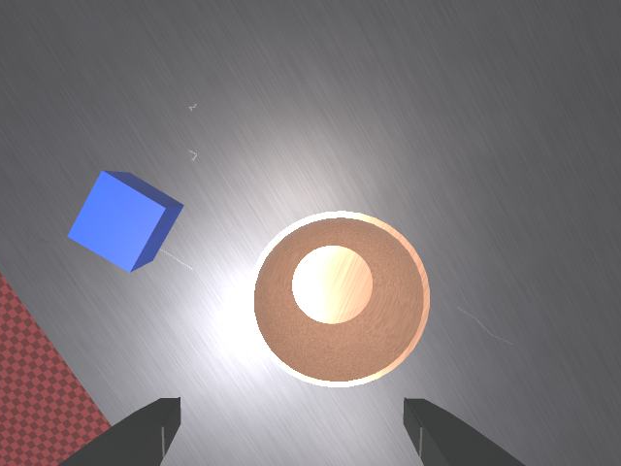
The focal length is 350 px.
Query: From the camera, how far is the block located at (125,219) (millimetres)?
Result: About 172 mm from the camera.
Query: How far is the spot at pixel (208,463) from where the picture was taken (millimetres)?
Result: Estimated at 222 mm.
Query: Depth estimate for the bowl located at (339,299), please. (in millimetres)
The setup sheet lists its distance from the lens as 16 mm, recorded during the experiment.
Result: About 207 mm, going by the photo. Is 16 mm a typo?
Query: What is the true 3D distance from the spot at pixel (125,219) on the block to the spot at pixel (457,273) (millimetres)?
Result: Around 186 mm, point to point.
